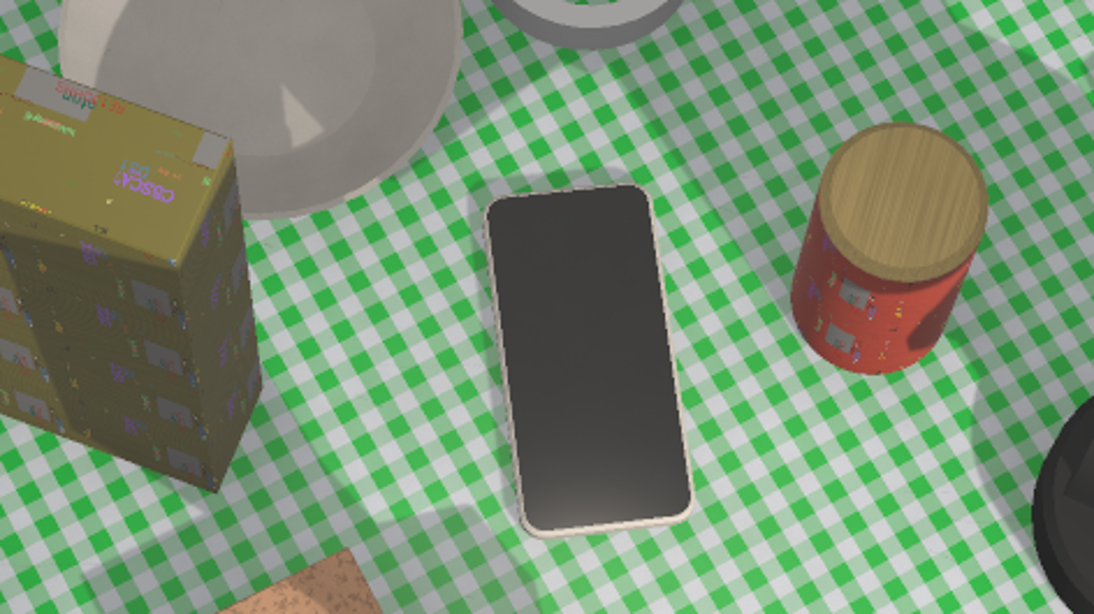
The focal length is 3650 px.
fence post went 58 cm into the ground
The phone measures 7 cm across.
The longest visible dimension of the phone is 15 cm.
